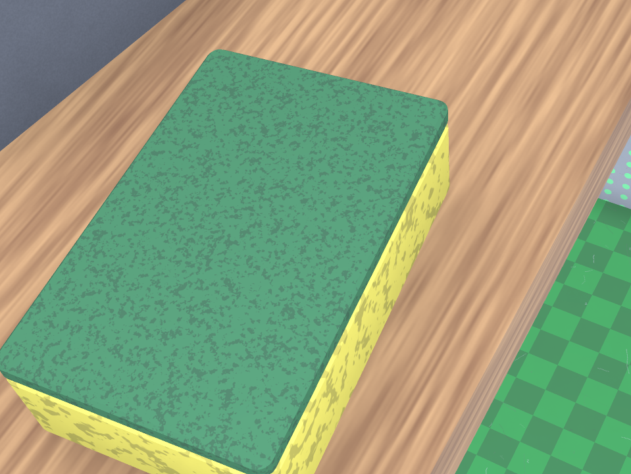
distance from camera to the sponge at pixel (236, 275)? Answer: 23.4 cm
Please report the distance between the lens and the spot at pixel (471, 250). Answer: 27.1 cm
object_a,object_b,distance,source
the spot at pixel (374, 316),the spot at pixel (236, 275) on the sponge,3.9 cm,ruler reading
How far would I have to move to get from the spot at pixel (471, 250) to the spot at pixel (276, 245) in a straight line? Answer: 6.5 cm
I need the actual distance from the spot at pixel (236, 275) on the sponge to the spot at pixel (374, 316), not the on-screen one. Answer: 3.9 cm
